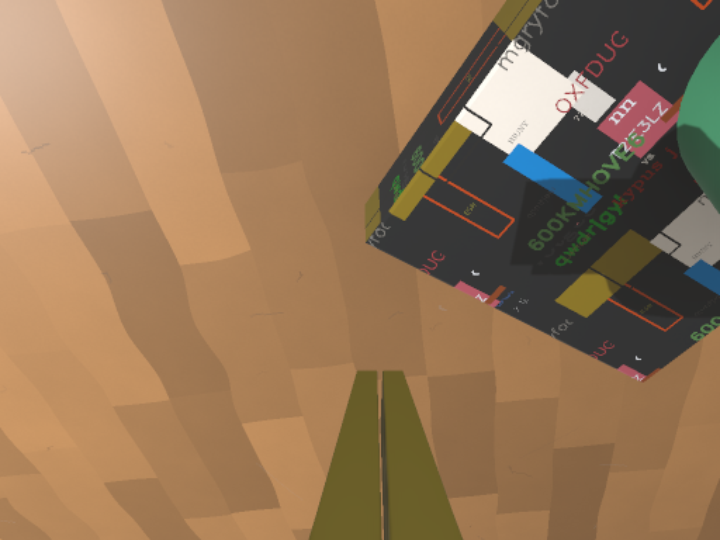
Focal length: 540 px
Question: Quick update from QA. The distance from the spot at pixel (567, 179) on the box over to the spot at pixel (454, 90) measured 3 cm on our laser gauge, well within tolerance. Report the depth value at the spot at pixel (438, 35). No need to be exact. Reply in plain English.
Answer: That's 11 cm.

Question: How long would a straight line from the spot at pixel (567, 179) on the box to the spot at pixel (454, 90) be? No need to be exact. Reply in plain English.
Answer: Using the given value, 3 cm.

